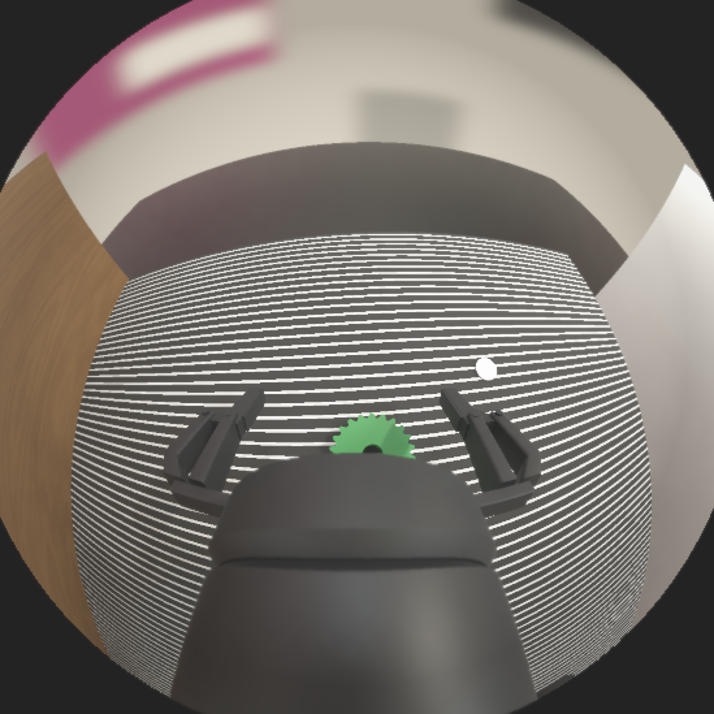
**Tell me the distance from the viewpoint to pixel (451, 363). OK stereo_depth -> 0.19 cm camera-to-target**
Roughly 0.194 m. The 0.19 cm figure must have the wrong number or unit.

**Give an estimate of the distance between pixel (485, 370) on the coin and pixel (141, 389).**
0.34 m

